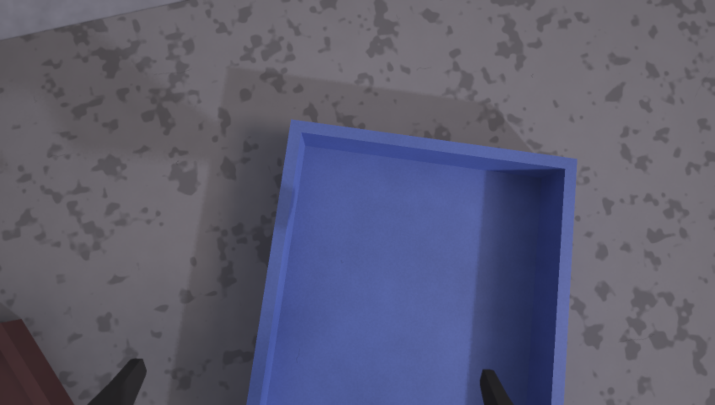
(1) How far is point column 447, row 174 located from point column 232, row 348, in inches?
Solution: 4.6 inches
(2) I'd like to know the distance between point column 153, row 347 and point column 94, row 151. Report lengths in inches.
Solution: 3.4 inches
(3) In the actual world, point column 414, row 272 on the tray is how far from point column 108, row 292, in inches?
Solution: 5 inches
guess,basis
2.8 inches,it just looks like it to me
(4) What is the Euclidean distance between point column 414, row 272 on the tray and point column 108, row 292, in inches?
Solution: 5 inches
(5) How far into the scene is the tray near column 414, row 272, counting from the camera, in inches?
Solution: 6.8 inches
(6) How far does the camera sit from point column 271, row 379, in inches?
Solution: 6.5 inches
